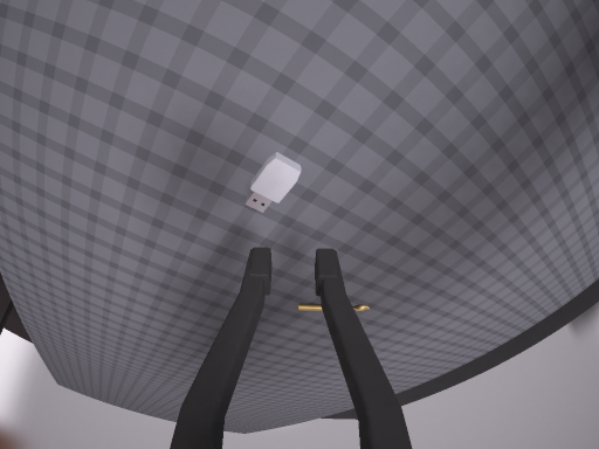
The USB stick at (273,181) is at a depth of 15.7 centimetres.
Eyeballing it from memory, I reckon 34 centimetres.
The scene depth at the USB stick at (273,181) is 15.7 centimetres.
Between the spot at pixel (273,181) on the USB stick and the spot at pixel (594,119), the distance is 22.7 centimetres.
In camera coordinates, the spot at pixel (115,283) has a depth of 23.5 centimetres.
